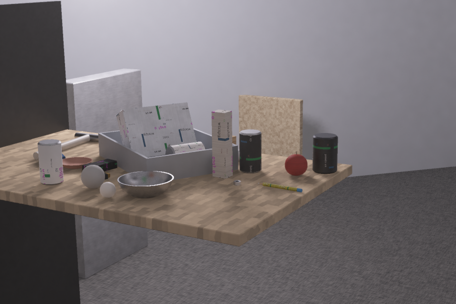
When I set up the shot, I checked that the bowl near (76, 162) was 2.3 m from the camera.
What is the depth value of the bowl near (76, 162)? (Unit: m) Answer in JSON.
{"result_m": 2.3}
